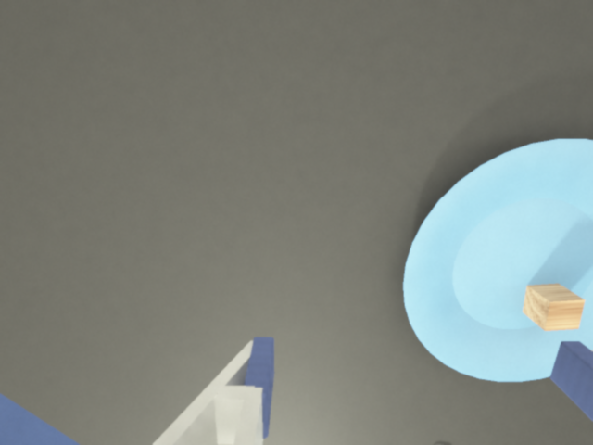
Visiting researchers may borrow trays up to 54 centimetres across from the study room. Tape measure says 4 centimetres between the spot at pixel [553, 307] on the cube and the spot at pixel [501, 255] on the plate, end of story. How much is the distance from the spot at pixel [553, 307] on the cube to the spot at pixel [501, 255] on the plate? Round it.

4 centimetres

